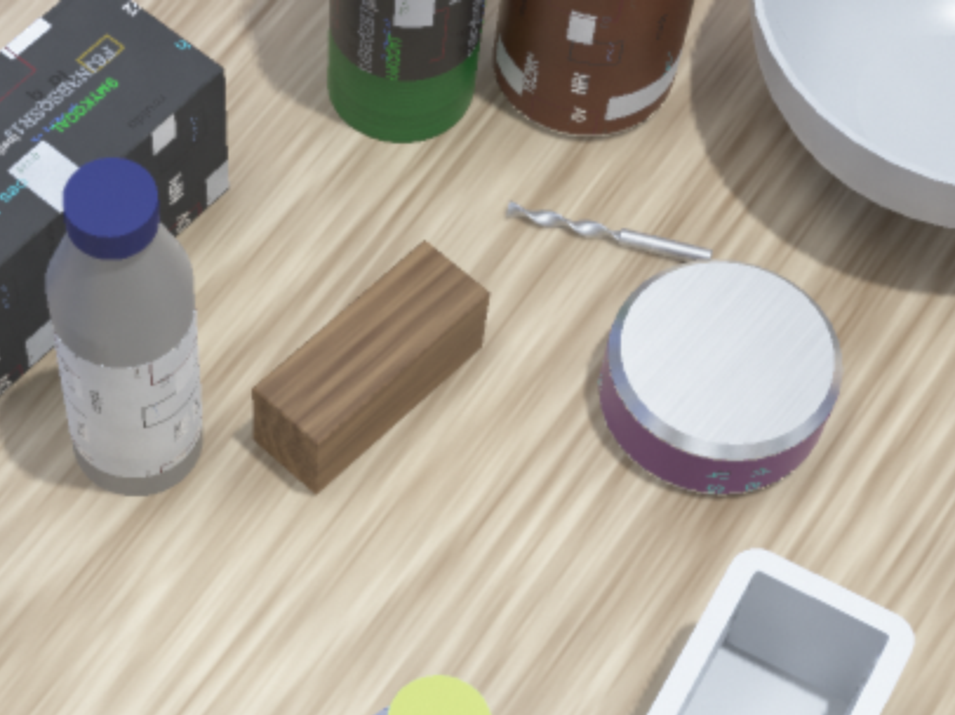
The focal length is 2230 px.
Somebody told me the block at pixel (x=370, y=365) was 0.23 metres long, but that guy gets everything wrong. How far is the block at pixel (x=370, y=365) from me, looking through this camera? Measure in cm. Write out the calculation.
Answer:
True size ≈ 9.8 cm
Opposite edges: (272, 452), (470, 275)
Apparent size = √((470 - 272)² + (452 - 275)²) = 266 px
Distance = focal length × true size / apparent size = 2230 × 9.8 / 266 = 82.2 cm
